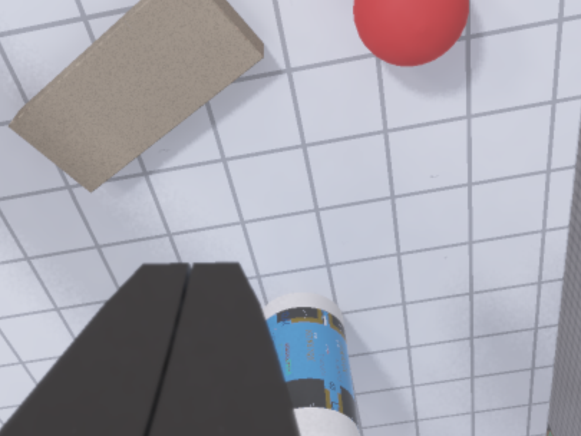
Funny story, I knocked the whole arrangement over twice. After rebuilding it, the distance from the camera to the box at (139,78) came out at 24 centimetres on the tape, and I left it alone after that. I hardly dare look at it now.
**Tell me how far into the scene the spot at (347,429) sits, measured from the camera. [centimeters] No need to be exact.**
28 centimetres

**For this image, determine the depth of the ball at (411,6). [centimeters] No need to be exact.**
20 centimetres

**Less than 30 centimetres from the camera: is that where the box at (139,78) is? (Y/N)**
Y

